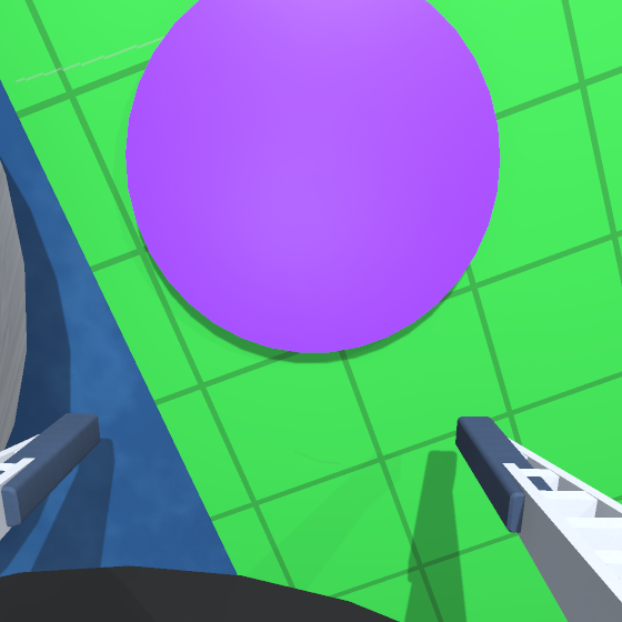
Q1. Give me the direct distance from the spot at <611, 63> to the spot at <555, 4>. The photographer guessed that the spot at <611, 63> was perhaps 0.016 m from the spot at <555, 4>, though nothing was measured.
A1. roughly 0.02 m

